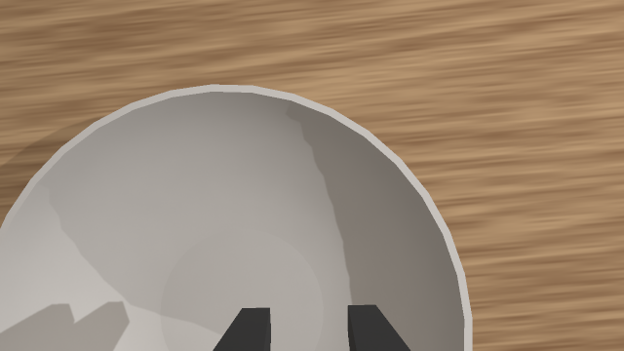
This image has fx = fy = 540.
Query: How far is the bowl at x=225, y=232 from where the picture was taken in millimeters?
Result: 265 mm
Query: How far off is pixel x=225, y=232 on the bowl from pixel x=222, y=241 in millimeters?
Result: 4 mm
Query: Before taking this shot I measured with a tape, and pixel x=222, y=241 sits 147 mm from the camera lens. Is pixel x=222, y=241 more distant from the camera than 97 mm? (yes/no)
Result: yes
